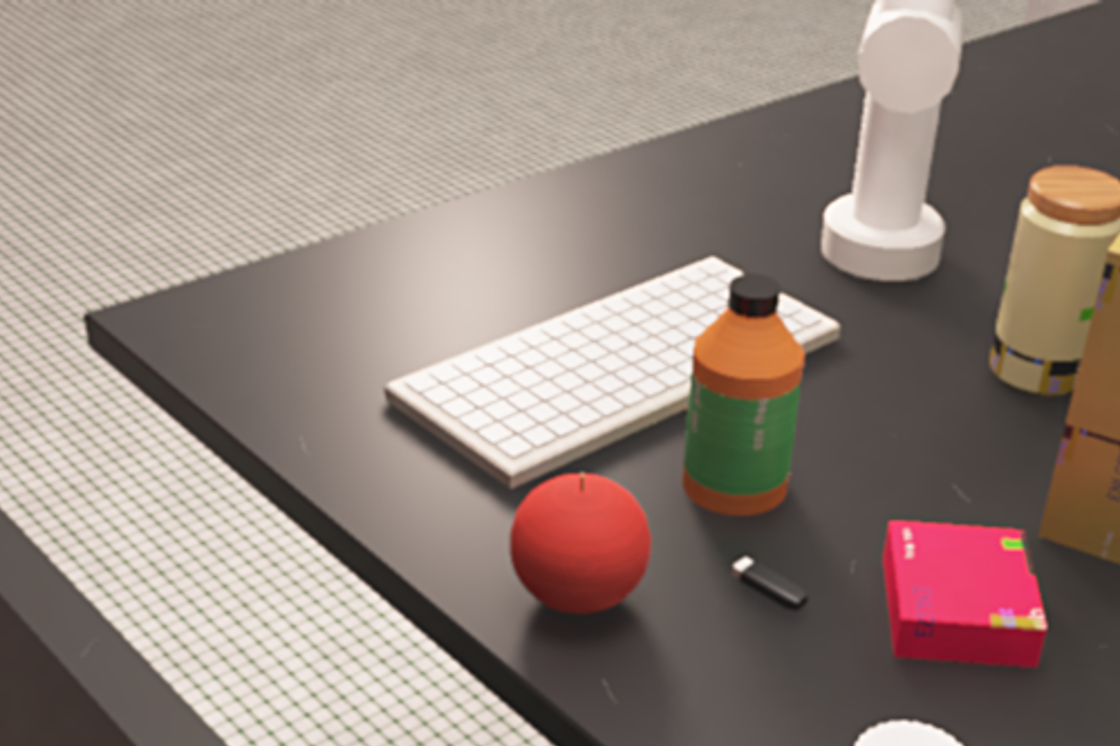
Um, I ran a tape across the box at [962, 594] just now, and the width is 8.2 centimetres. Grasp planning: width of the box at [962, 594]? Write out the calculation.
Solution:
True size = 8.2 cm (your figure)
There's nothing to calculate: the width is 8.2 cm.
